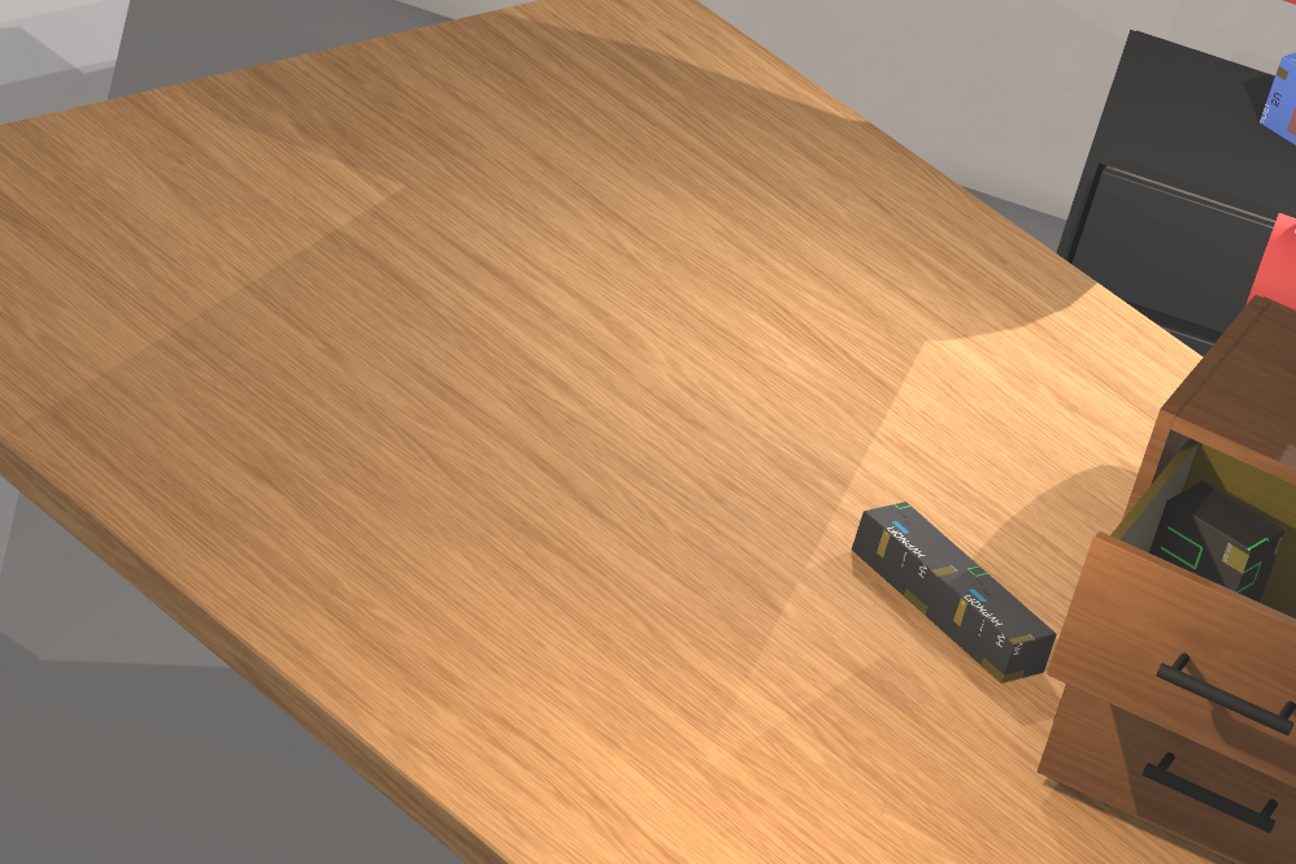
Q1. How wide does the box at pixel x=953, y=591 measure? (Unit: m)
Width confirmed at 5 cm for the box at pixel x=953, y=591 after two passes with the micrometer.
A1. 0.05 m

